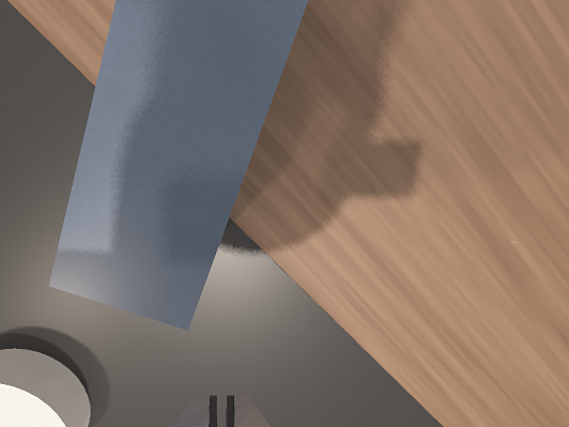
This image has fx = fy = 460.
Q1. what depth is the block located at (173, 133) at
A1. Approximately 102 mm

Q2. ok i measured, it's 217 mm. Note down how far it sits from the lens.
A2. 217 mm

